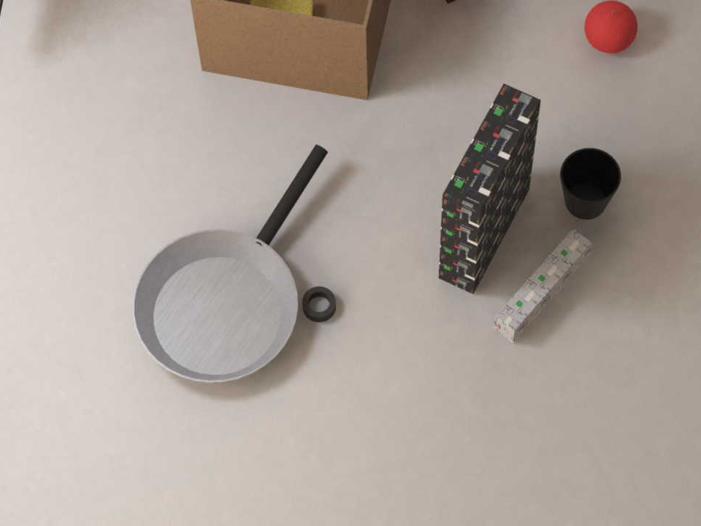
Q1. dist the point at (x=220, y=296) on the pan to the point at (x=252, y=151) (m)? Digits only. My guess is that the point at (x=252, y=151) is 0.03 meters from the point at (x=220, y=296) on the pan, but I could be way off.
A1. 0.24

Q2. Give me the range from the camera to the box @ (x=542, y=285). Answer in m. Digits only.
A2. 3.18

